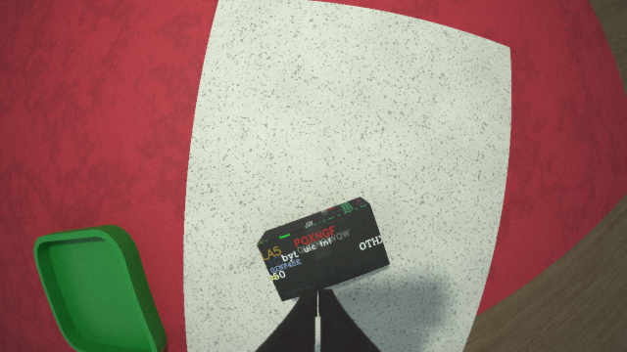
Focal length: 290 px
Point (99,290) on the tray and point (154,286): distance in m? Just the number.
0.09

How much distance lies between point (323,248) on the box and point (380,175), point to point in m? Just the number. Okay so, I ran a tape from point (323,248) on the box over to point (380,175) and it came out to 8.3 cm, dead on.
0.083

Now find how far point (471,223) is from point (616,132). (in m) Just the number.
0.299

